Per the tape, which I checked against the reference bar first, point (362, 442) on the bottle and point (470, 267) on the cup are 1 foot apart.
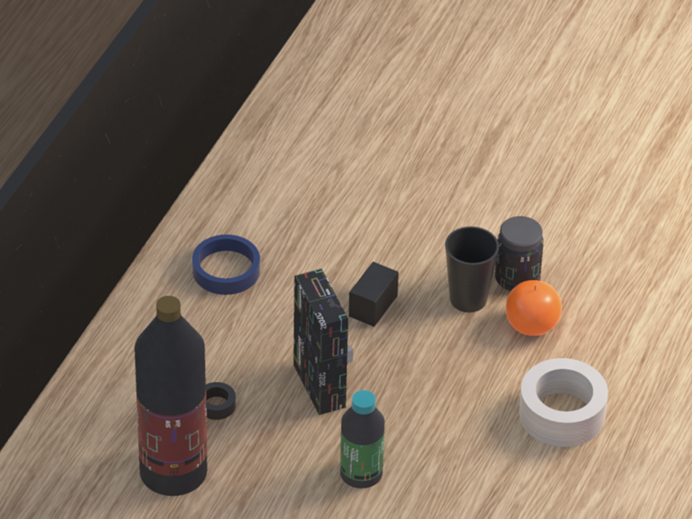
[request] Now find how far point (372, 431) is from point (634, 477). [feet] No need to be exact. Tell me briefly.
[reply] 1 foot
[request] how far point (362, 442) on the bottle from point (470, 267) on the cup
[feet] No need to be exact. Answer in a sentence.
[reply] I'll go with the given 1 foot.
